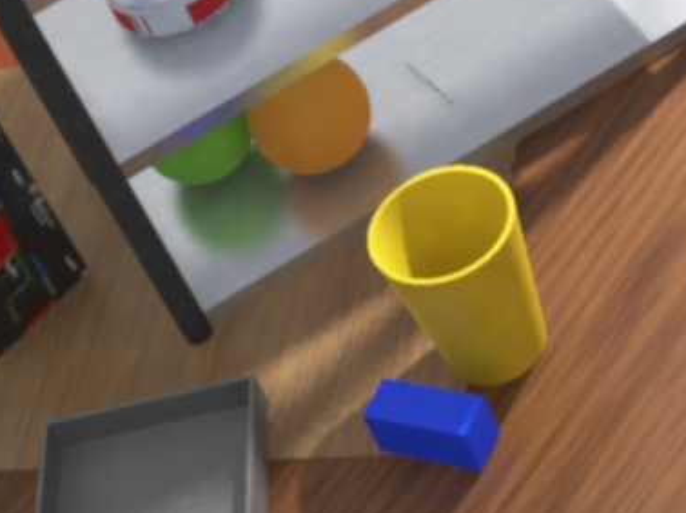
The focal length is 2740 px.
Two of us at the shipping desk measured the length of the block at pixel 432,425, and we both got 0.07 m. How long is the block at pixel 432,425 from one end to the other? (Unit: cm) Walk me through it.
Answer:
Physical size ≈ 7.0 cm, as given
So the length is 7.0 cm.
